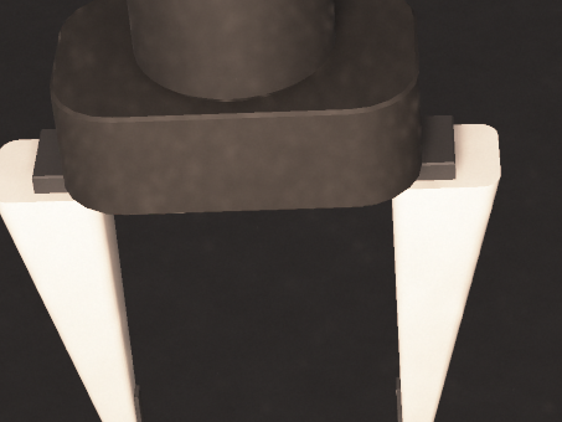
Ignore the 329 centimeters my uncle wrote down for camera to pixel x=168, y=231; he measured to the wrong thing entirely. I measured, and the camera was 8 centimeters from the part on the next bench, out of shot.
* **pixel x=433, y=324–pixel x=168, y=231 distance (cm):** 227
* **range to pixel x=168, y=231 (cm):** 292
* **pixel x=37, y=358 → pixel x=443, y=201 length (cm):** 208
